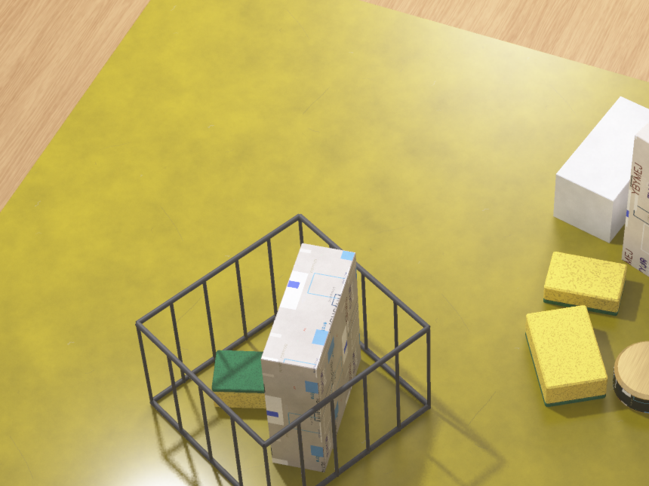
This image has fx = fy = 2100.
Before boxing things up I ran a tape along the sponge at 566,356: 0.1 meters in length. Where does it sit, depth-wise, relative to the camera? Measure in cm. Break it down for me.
Actual size ≈ 10.0 cm, as given
Edge pixels: (553, 310), (579, 402)
Size in the image = sqrt((579 - 553)^2 + (402 - 310)^2) = 96 px
Distance from the camera = focal length * actual size / size in the image = 2100 * 10.0 / 96 = 218.8 cm
